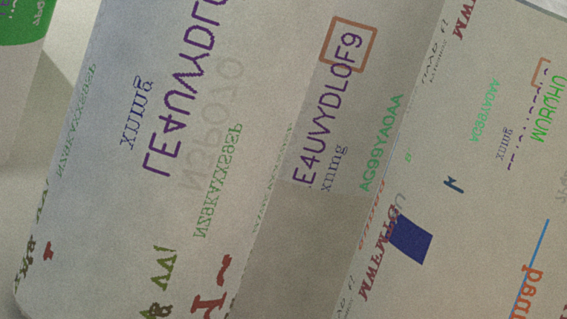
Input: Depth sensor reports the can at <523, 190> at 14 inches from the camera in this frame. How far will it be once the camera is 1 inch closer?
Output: 13 inches
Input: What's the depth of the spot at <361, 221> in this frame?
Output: 16.9 inches
